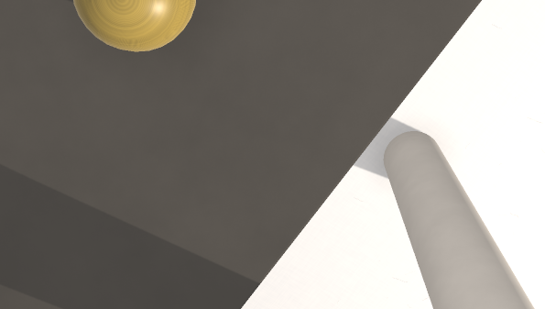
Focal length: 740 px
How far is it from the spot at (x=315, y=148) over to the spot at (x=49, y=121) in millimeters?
168 mm
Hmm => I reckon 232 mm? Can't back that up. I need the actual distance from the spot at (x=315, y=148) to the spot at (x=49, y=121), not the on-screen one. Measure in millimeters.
168 mm
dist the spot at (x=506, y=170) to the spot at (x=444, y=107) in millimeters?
146 mm
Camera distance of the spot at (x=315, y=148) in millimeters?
468 mm
